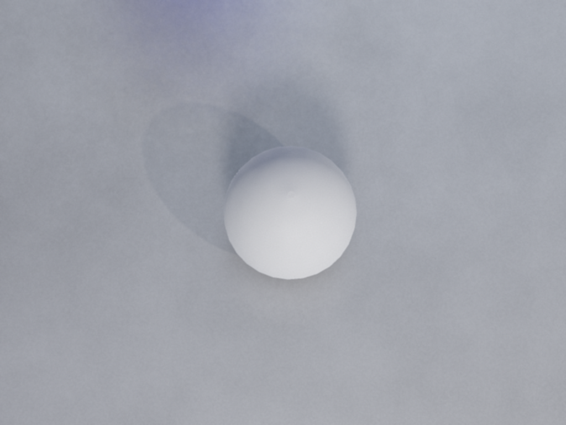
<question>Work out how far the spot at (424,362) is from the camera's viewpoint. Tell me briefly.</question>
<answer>Around 37.7 cm.</answer>
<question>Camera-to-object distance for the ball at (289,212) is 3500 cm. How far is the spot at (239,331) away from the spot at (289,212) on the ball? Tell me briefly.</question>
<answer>~5.4 cm</answer>
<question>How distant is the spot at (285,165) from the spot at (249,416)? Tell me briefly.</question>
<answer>Roughly 8.4 cm in a straight line.</answer>
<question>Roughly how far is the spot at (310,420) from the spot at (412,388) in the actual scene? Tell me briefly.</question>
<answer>Close to 3.5 cm.</answer>
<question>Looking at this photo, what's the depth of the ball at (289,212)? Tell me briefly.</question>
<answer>I think there's been a mix-up: it looks like 34.6 cm, not 3500 cm.</answer>
